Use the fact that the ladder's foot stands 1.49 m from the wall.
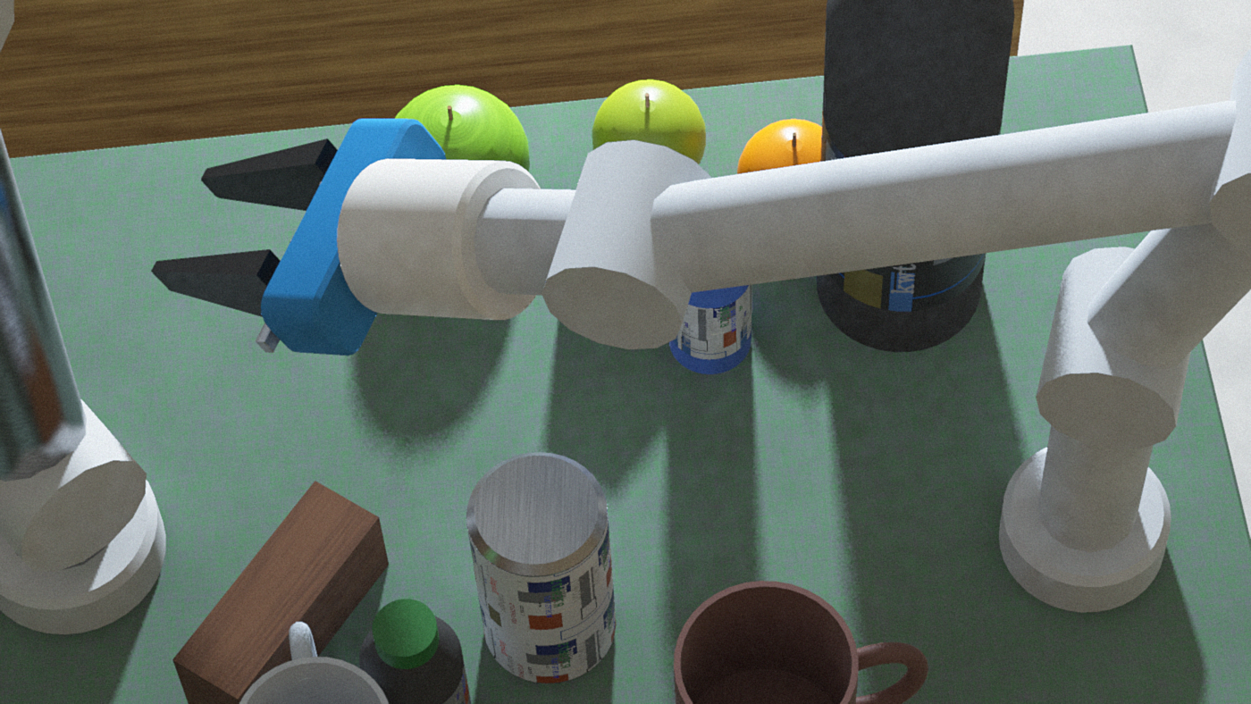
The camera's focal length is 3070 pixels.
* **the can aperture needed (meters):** 0.06
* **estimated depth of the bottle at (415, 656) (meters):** 1.42
